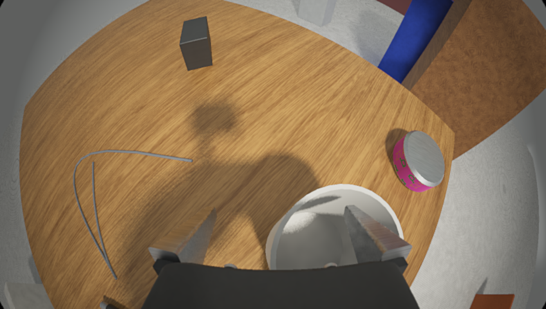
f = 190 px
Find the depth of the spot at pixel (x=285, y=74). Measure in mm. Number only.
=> 289
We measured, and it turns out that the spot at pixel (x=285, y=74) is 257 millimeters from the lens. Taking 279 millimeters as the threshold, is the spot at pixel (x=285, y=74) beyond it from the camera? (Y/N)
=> N.
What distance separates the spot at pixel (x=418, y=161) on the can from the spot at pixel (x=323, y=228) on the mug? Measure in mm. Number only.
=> 133
